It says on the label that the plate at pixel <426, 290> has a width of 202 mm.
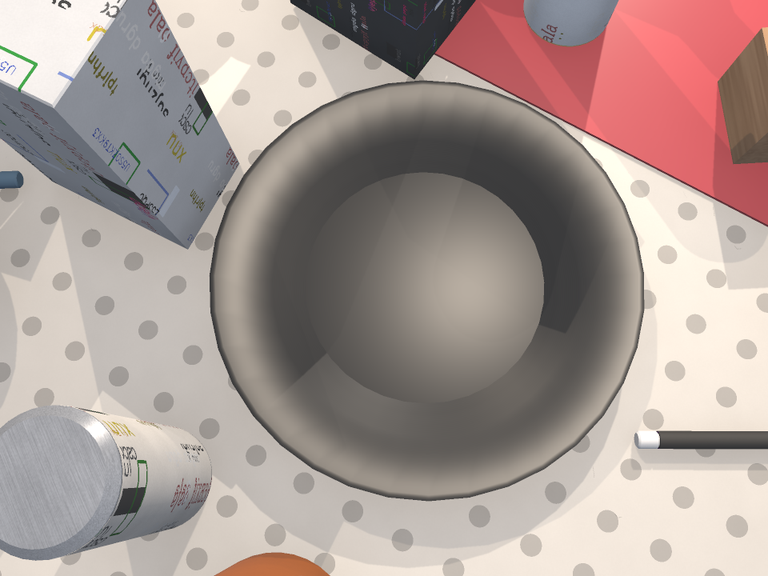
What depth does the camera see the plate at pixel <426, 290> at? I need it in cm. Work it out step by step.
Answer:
Real span = 20.2 cm (as stated)
Edge pixels: (210, 290), (643, 290)
Apparent span = 643 - 210 = 433 px
Focal length ~ 710 px
Distance from the camera = focal length * real span / apparent span = 710 * 20.2 / 433 = 33.1 cm
